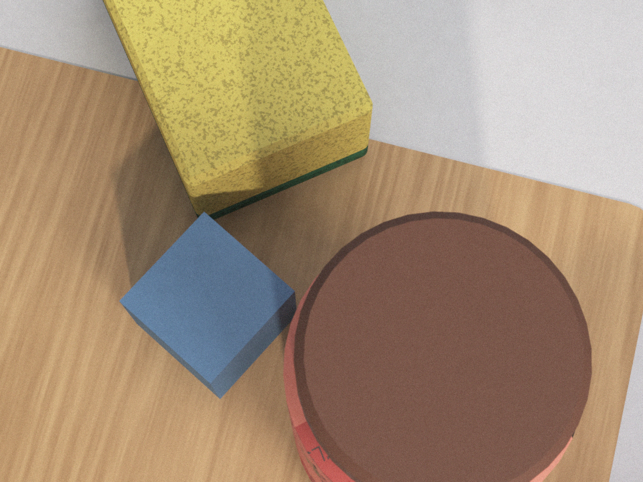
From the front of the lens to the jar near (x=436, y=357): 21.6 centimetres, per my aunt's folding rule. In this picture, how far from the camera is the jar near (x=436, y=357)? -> 21.6 centimetres
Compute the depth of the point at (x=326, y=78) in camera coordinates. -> 30.8 centimetres
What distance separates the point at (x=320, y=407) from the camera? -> 21.4 centimetres
